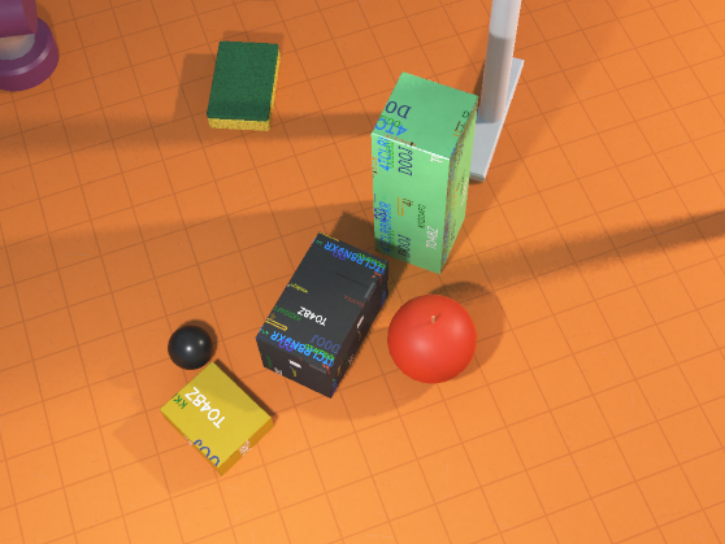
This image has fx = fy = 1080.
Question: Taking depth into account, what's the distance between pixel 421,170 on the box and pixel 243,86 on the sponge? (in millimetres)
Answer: 316mm

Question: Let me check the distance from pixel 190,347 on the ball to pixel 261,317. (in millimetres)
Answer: 87mm

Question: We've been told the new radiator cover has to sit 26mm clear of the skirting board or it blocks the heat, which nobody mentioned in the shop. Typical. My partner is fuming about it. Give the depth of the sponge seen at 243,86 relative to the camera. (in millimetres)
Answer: 1155mm

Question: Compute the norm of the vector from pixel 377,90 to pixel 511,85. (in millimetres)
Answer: 145mm

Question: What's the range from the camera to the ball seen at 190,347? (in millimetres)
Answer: 1000mm

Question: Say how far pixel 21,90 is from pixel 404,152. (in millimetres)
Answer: 504mm

